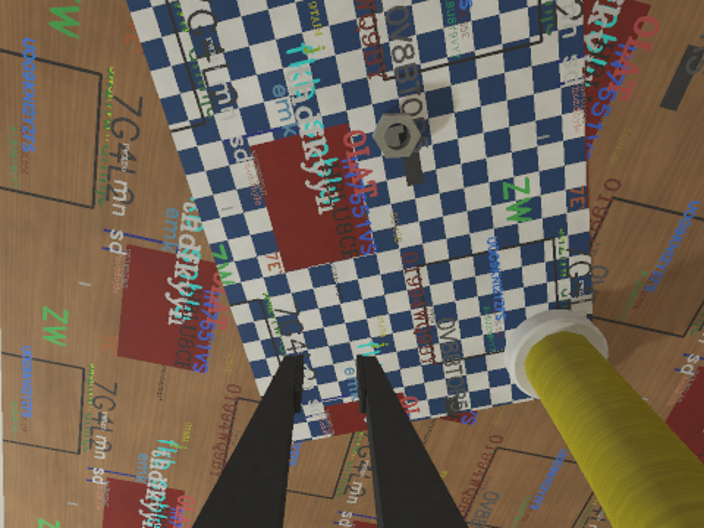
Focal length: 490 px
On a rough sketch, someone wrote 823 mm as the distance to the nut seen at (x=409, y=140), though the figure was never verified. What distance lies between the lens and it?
388 mm.
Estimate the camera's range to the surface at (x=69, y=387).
481 mm.
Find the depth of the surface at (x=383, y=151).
390 mm.
